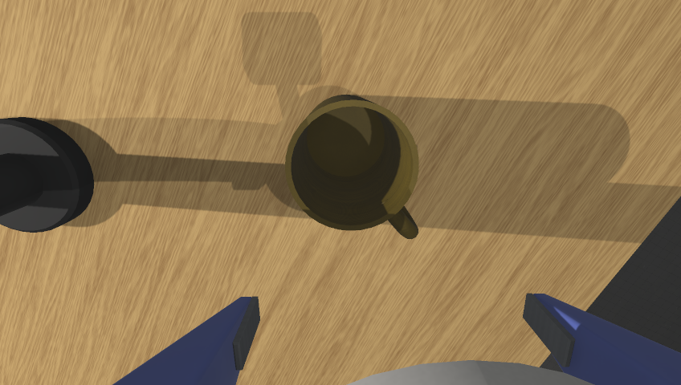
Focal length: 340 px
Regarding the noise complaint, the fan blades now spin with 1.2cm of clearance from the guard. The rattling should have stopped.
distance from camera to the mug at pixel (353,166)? 27.3cm
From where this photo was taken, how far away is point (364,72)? 25.6cm
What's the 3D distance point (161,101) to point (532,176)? 30.4cm
